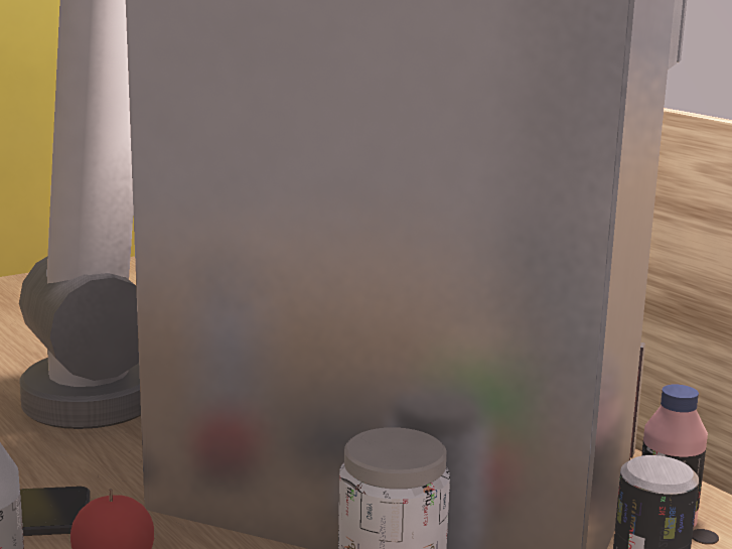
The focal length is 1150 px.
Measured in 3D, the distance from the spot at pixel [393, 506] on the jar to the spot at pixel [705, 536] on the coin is 33 cm.
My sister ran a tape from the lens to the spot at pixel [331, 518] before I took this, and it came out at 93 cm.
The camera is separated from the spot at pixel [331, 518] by 93 cm.
